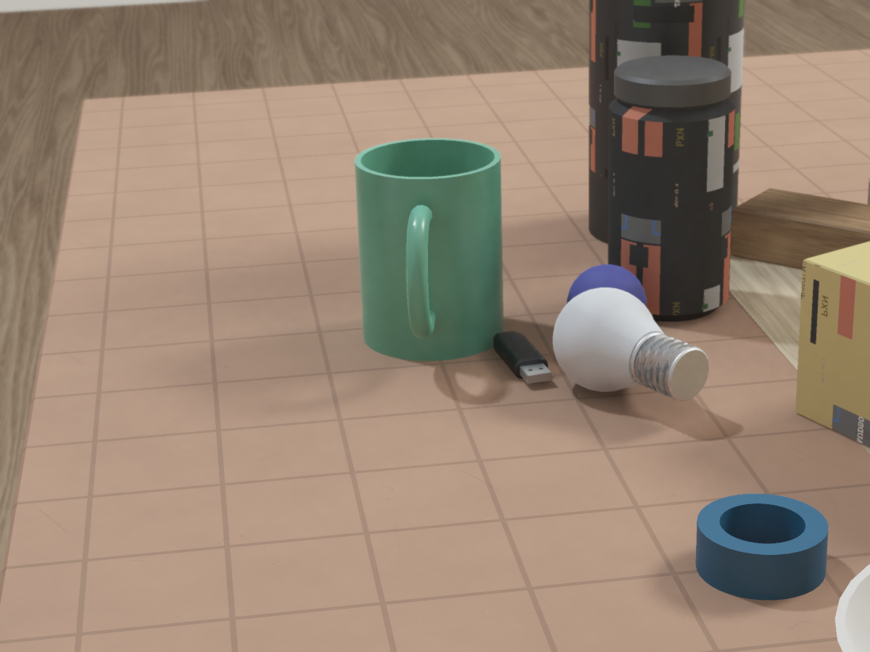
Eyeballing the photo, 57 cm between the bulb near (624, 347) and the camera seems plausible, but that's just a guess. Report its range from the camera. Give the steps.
Actual size ≈ 4.2 cm
Edges: (626, 387), (637, 298)
Size in the image = √((637 - 626)² + (387 - 298)²) = 90 px
Focal length ≈ 1740 px
Distance from the camera = focal length · actual size / size in the image = 1740 · 4.2 / 90 = 81.2 cm
